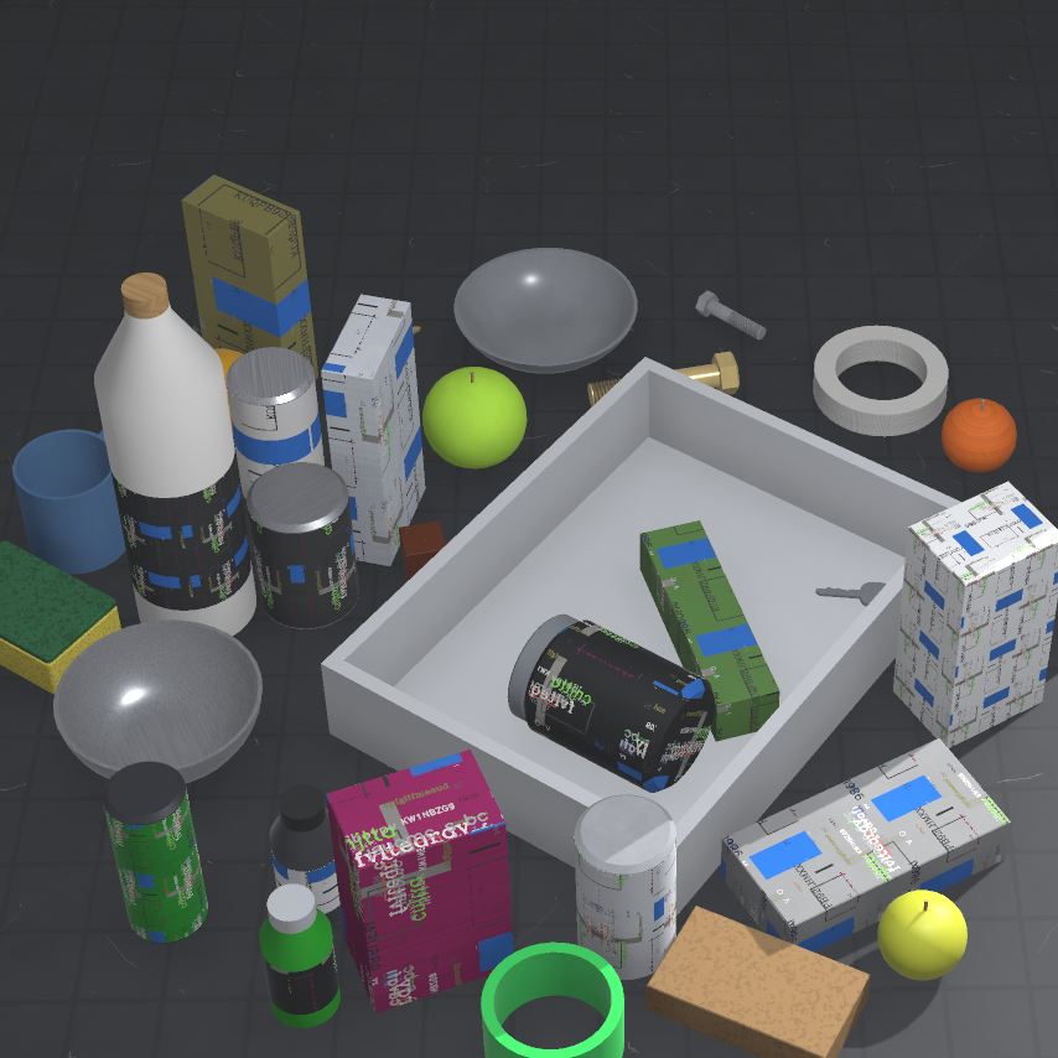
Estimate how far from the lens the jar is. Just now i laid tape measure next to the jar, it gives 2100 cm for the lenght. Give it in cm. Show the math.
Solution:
2100 cm can't be right, so I'll go by the picture.
Real span ~ 14.3 cm
Opposite edges: (521, 654), (700, 747)
Span in the image = sqrt((700 - 521)**2 + (747 - 654)**2) = 202 px
Focal length ~ 2730 px
Distance = focal length * real span / span in the image = 2730 * 14.3 / 202 = 193.3 cm
